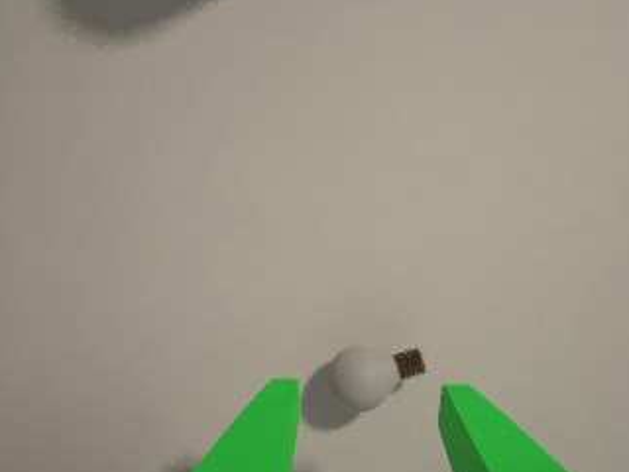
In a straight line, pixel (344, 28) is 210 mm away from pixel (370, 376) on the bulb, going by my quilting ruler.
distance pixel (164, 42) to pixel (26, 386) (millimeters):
221
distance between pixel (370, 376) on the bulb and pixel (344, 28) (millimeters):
210
